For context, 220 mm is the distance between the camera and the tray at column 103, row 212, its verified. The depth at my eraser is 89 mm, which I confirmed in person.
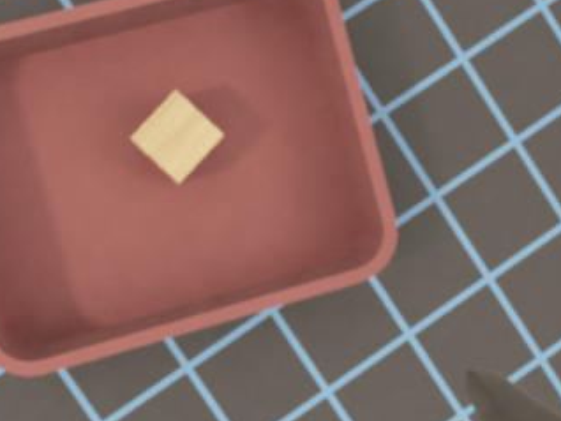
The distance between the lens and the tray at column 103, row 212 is 220 mm.
